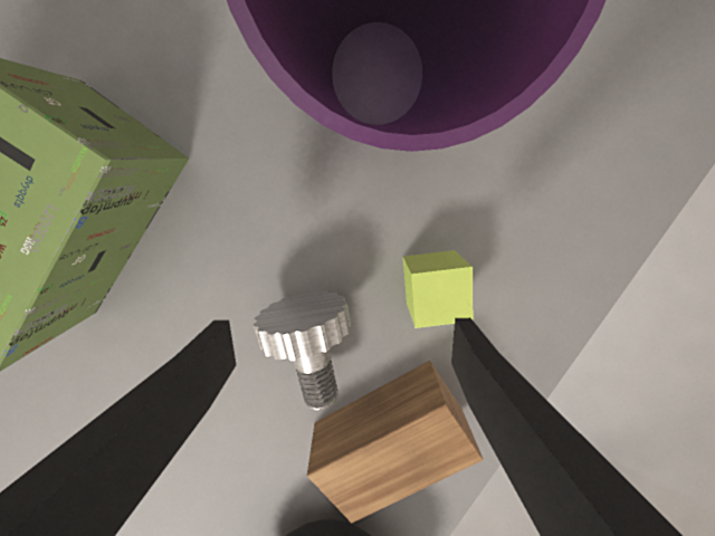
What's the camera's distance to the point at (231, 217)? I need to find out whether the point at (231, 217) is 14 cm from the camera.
18 cm
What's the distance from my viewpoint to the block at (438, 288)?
16.3 cm
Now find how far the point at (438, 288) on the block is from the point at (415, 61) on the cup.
10.7 cm
